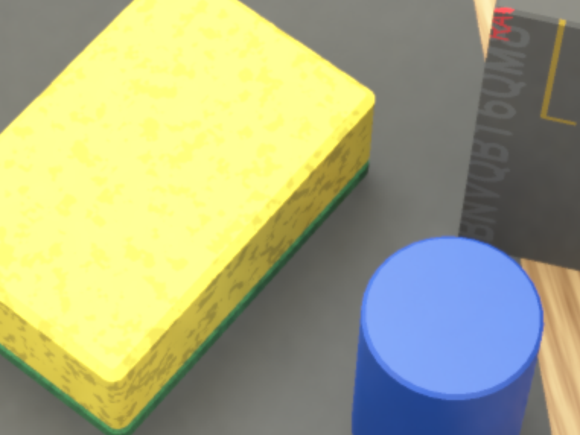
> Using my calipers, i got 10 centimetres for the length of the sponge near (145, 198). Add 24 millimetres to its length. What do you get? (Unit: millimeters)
124 millimetres
